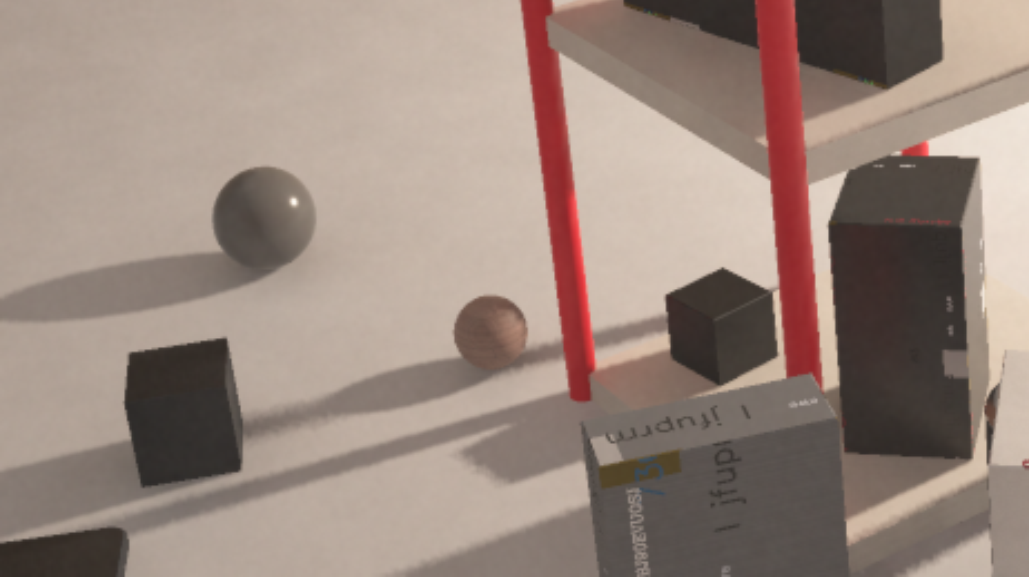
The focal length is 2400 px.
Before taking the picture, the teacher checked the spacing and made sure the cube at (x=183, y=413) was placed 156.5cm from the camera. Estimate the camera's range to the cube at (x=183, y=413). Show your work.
Depth = 156.5 cm, as given
There's nothing to calculate: the depth is 156.5 cm.
